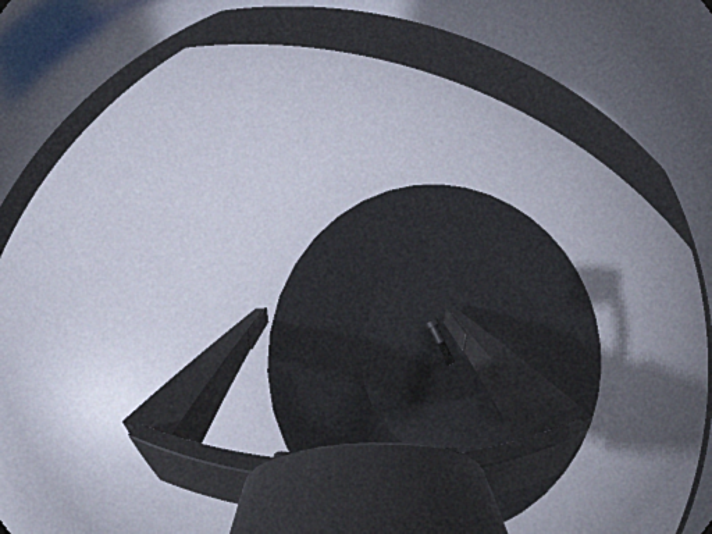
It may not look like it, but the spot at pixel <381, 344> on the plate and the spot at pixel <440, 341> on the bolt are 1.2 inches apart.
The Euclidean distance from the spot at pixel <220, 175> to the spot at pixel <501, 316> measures 8.5 inches.
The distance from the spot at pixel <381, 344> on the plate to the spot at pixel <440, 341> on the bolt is 1.2 inches.
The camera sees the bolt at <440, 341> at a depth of 5.2 inches.
